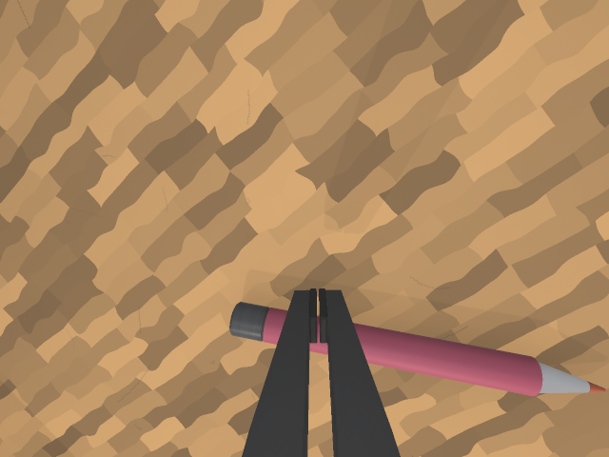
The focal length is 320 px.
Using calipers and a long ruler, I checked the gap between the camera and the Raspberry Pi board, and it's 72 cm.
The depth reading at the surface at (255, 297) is 14 cm.
